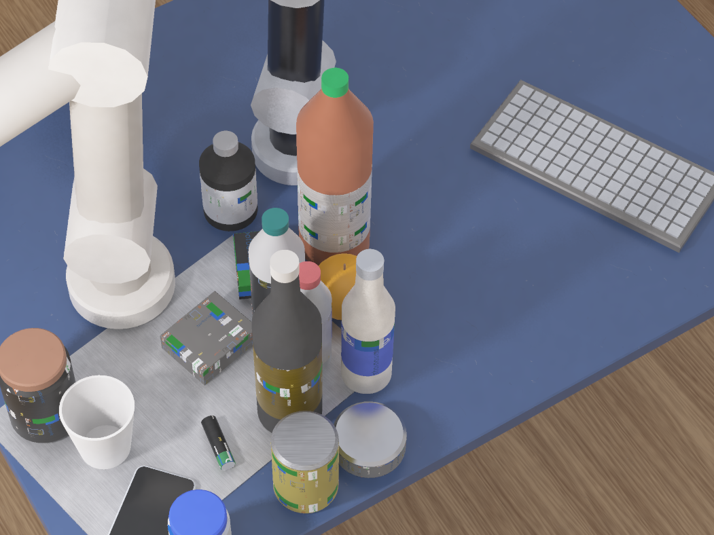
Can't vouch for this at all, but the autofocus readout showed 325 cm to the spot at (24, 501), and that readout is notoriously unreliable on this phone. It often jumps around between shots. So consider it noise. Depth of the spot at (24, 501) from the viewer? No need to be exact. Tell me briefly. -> That's 284 cm.
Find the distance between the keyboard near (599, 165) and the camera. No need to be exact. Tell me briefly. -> Depth: 223 cm.
